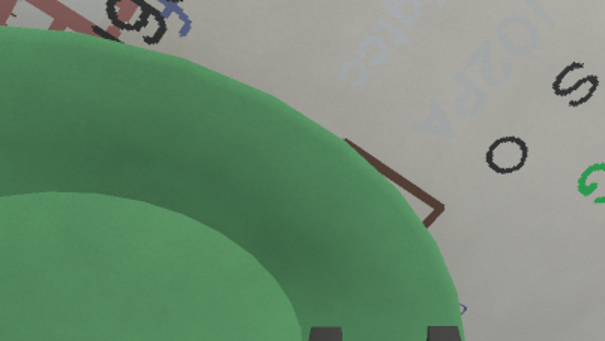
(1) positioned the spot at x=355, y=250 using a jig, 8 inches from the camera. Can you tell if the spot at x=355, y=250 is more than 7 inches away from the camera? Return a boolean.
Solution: true
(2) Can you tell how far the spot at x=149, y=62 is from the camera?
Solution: 6 inches
